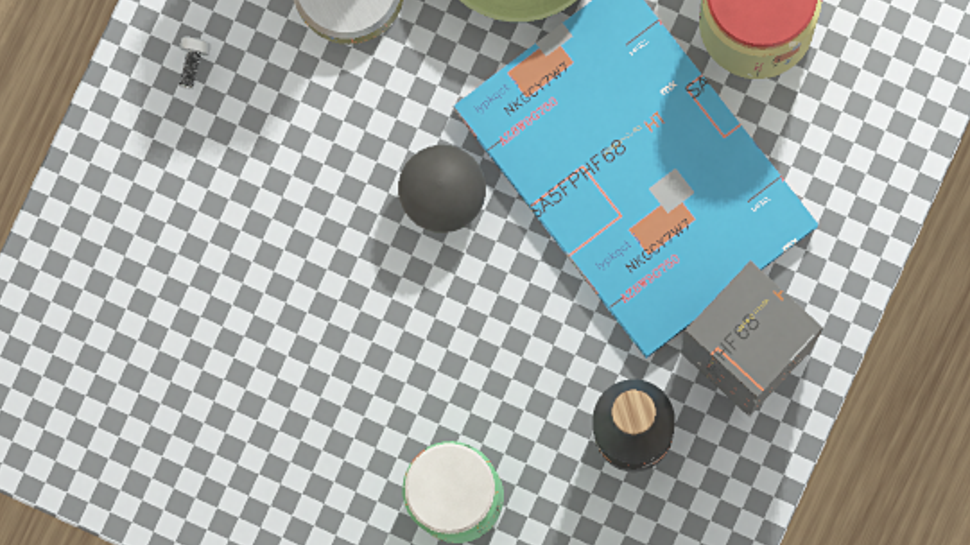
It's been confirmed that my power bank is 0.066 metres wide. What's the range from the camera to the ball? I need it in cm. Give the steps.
Real span ~ 6.4 cm
Endpoints: (398, 189), (485, 189)
Apparent span = 485 - 398 = 87 px
Focal length ~ 3820 px
Depth = focal length * real span / apparent span = 3820 * 6.4 / 87 = 281.0 cm
